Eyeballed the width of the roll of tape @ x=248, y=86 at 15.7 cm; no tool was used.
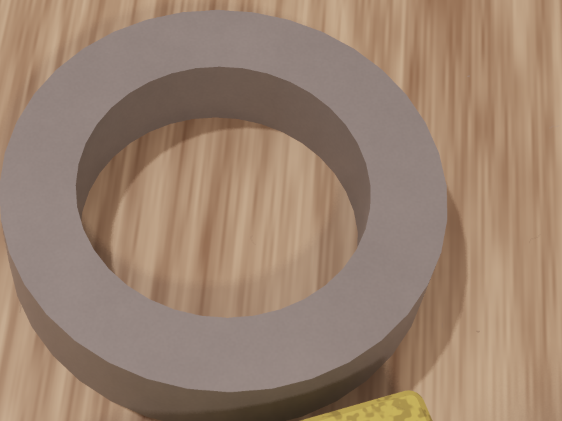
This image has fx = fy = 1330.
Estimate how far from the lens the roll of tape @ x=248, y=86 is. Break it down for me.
True size ≈ 11.4 cm
Endpoints: (11, 136), (423, 298)
Size in the image = √((423 - 11)² + (298 - 136)²) = 443 px
Distance from the camera = focal length · true size / size in the image = 1330 · 11.4 / 443 = 34.2 cm
